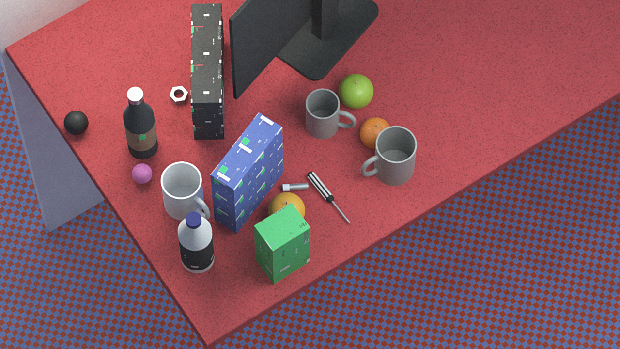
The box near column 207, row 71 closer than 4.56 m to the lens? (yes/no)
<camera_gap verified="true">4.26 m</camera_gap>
yes
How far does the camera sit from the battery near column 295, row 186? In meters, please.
4.33 m
